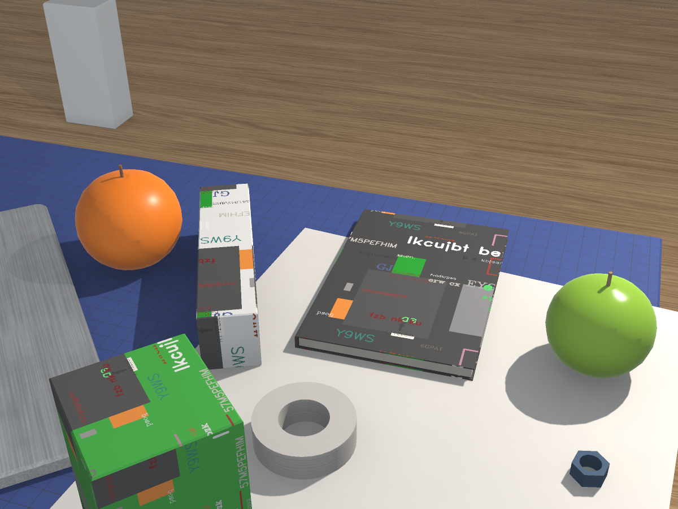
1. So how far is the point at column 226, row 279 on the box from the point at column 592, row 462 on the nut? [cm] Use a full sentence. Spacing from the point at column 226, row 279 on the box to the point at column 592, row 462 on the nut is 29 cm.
The distance from the point at column 226, row 279 on the box to the point at column 592, row 462 on the nut is 29 cm.
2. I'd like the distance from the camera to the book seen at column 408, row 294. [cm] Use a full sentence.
Along the camera's viewing axis, the book seen at column 408, row 294 is 68.5 cm out.
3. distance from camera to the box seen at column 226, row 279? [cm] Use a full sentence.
The distance between the lens and the box seen at column 226, row 279 is 63.9 cm.
